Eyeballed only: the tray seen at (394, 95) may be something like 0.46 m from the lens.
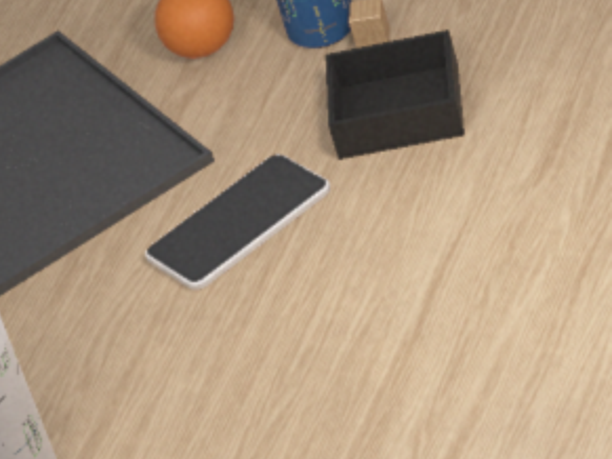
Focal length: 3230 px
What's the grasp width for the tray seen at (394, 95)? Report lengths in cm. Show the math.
Distance ≈ 273.7 cm
Edges: (329, 108), (459, 82)
Size in the image = √((459 − 329)² + (108 − 82)²) = 133 px
True size = distance × size in the image ÷ focal length = 273.7 × 133 ÷ 3230 = 11.3 cm
